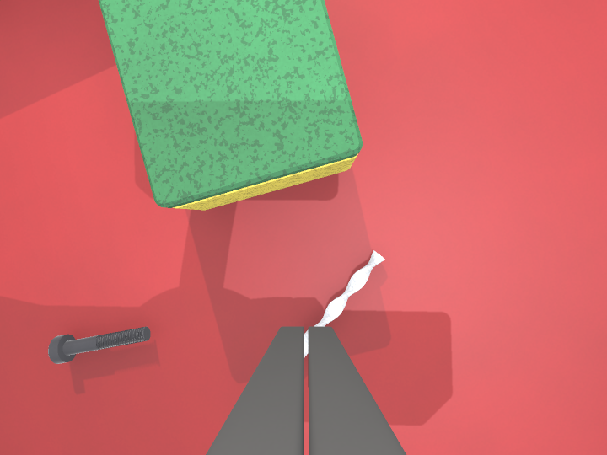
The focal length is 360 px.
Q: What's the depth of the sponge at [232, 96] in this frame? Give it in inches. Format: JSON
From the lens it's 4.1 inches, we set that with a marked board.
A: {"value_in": 4.1}
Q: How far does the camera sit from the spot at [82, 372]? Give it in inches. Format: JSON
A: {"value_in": 5.9}
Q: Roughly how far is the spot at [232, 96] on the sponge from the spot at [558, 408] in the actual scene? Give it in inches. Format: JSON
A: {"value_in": 6.6}
